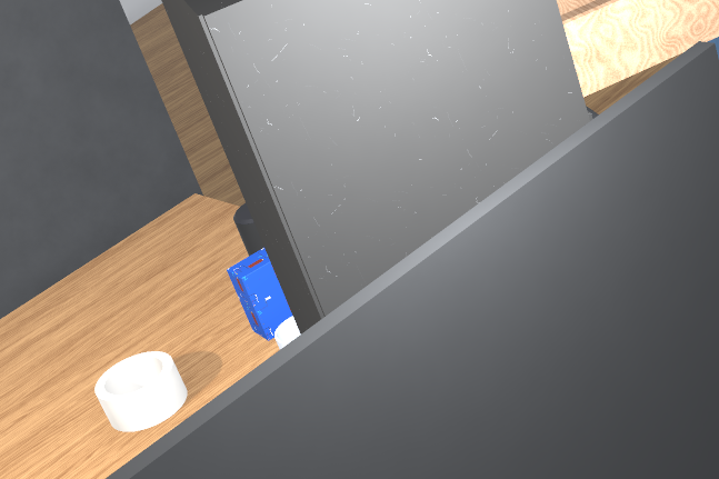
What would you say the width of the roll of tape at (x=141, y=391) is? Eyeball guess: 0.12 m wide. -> 0.1 m.
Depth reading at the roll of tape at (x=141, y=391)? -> 1.95 m.
